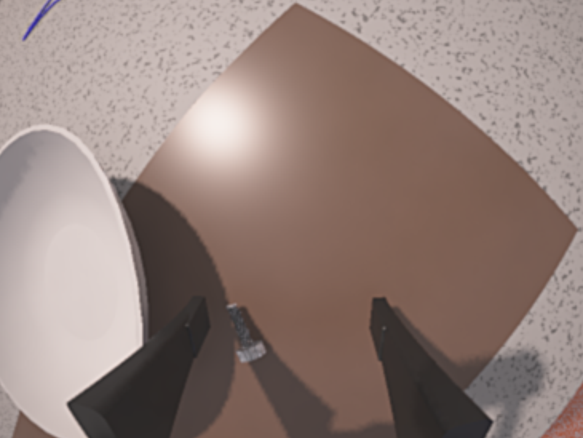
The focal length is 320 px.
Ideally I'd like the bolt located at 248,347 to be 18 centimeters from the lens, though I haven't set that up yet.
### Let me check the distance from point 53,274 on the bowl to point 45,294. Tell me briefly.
Looks like 2.1 centimeters.

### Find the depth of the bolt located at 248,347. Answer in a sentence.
It's roughly 14.9 centimeters from the lens.

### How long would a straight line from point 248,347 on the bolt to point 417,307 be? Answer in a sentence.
My estimate is 8.7 centimeters.

